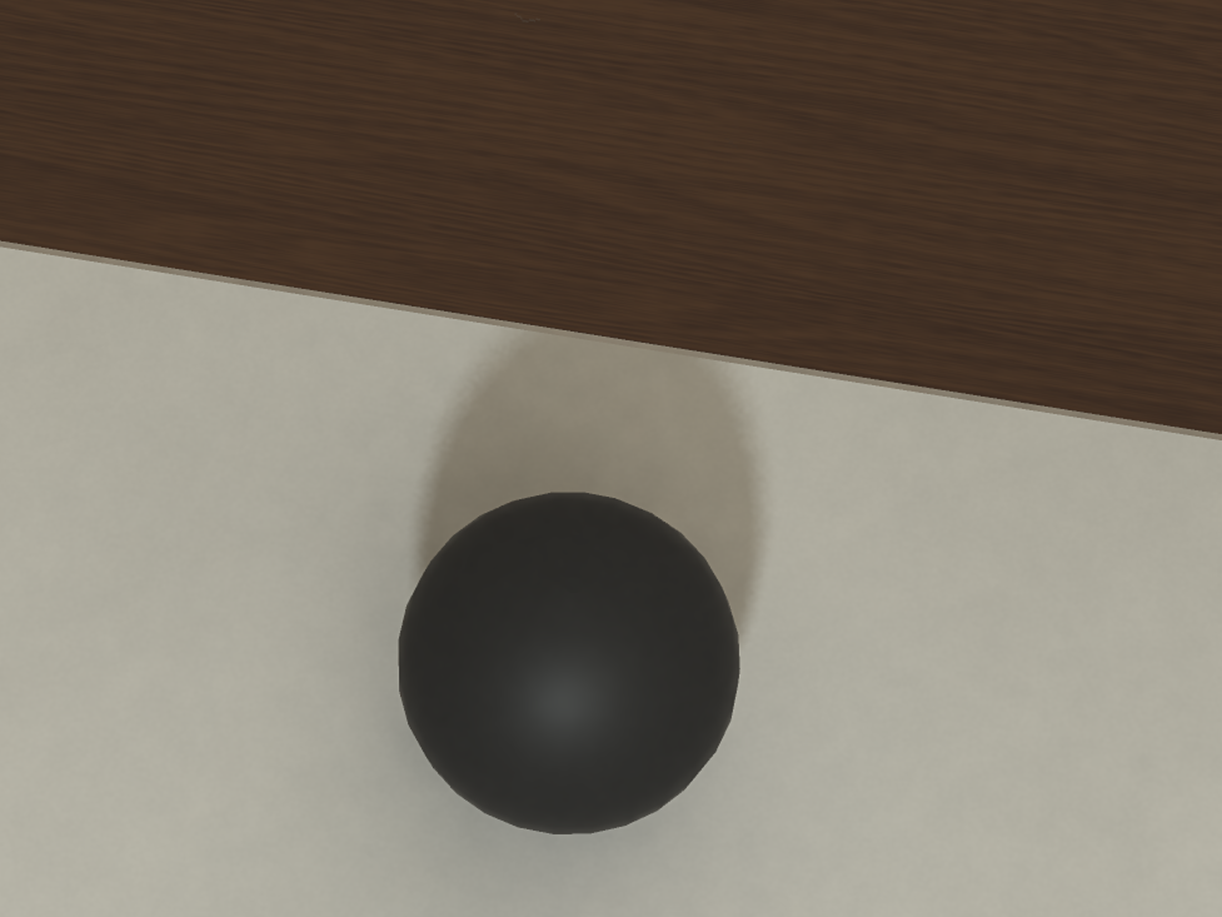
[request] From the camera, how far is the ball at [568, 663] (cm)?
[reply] 61.4 centimeters
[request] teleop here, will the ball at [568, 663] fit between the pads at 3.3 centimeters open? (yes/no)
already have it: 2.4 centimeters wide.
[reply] yes
